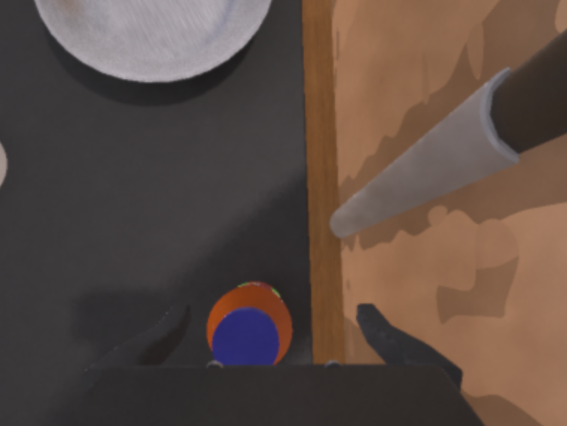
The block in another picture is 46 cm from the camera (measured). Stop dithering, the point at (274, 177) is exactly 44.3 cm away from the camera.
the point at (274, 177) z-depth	44.3 cm
